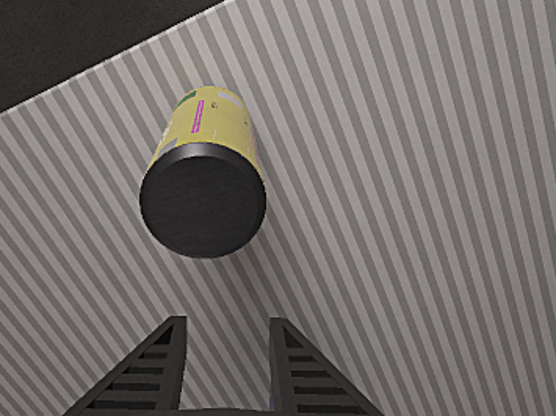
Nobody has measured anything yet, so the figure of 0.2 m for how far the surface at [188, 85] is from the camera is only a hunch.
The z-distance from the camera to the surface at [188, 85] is 0.3 m.
